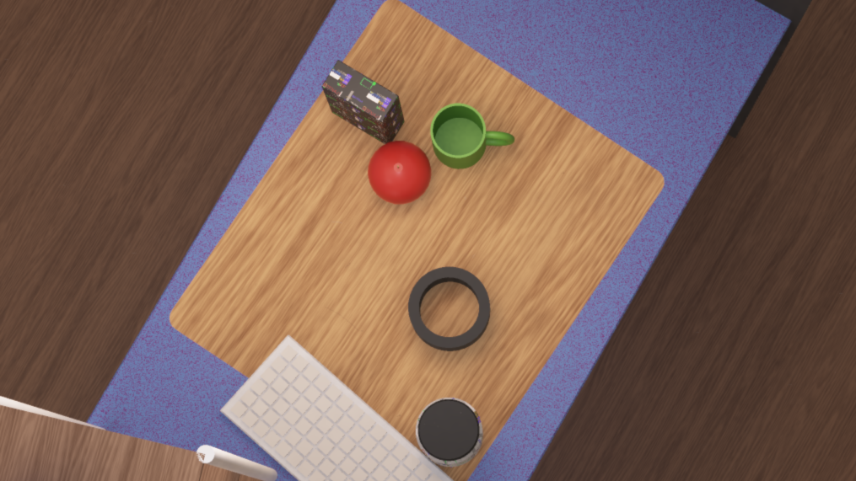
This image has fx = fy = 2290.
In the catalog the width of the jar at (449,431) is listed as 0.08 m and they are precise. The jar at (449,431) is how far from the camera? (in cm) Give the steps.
Physical span ≈ 8.0 cm (as stated)
Edge pixels: (416, 432), (482, 432)
Span in the image = 482 − 416 = 66 px
Distance = focal length × physical span ÷ span in the image = 2290 × 8.0 ÷ 66 = 277.6 cm
